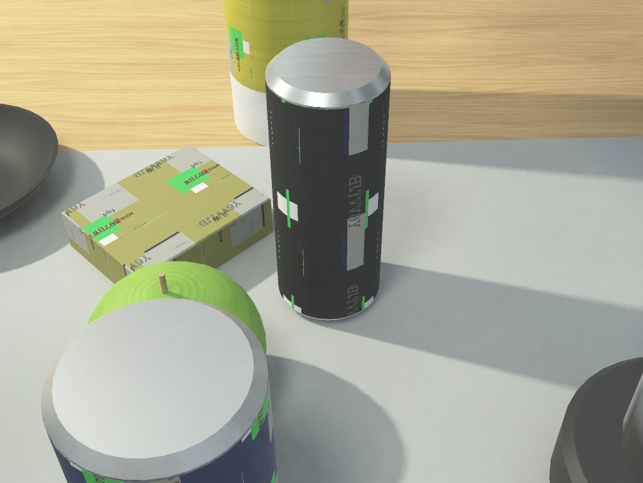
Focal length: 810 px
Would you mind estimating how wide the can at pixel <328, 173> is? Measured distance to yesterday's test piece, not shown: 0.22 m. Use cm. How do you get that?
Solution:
Distance from the camera ~ 36.5 cm
Edge pixels: (271, 178), (384, 178)
Apparent span = 384 - 271 = 113 px
Physical span = distance from the camera * apparent span / focal length = 36.5 * 113 / 810 = 5.1 cm
